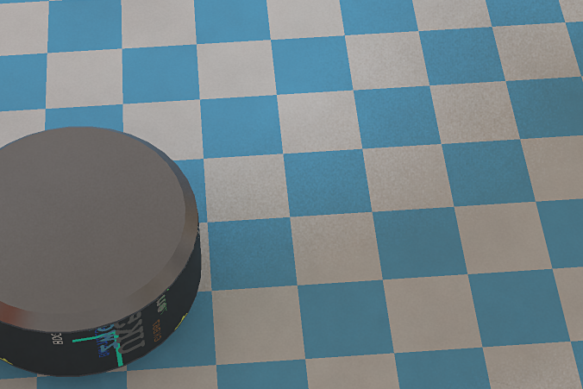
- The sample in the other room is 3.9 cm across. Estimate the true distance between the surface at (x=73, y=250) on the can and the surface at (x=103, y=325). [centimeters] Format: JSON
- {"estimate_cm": 2.8}
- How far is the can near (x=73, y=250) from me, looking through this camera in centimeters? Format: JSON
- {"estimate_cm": 46.7}
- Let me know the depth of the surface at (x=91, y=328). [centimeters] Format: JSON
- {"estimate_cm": 45.3}
